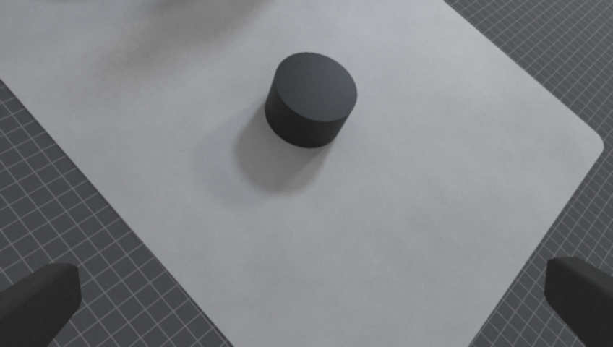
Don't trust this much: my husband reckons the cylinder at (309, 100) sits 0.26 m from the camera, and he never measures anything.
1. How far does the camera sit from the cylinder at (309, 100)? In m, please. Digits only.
0.306
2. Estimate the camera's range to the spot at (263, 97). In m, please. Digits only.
0.339
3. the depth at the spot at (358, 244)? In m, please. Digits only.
0.304
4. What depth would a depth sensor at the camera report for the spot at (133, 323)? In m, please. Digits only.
0.247
